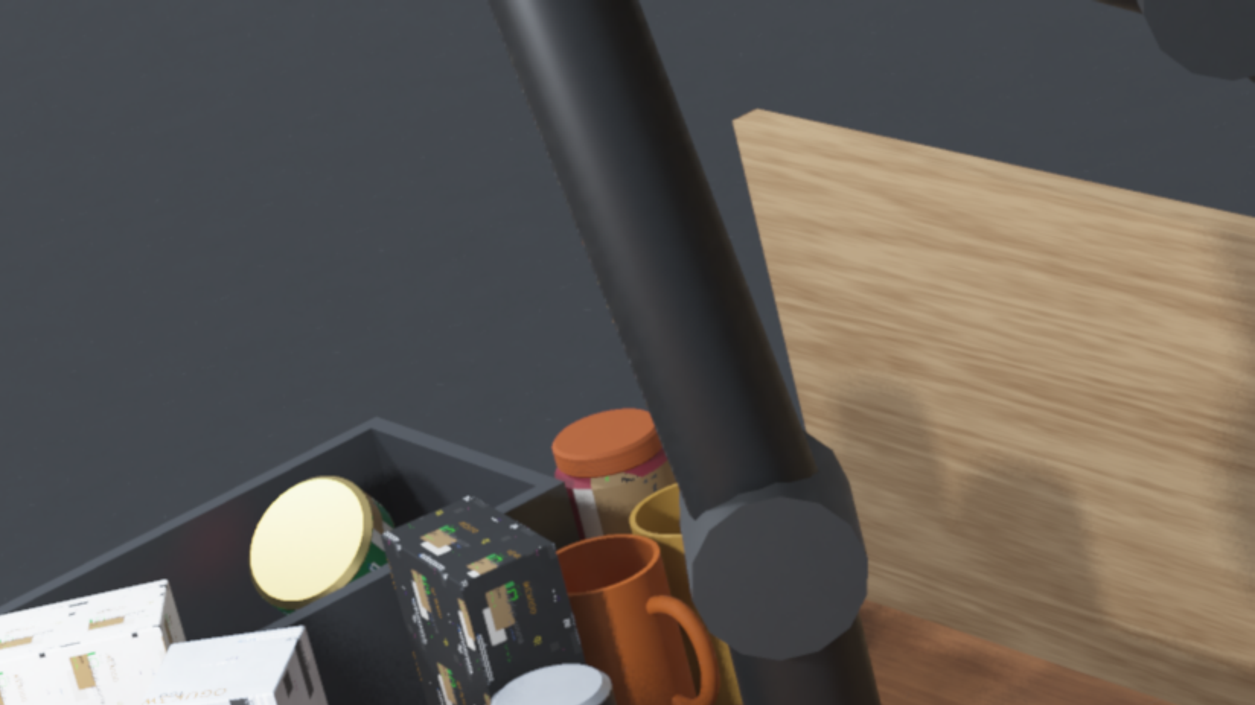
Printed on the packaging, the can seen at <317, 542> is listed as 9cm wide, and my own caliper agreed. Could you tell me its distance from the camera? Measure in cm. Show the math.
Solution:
True size ≈ 9.0 cm (your figure)
Opposite edges: (250, 571), (380, 504)
Apparent size = √((380 − 250)² + (571 − 504)²) = 146 px
Focal length ≈ 5050 px
Depth = focal length × true size ÷ apparent size = 5050 × 9.0 ÷ 146 = 311.3 cm
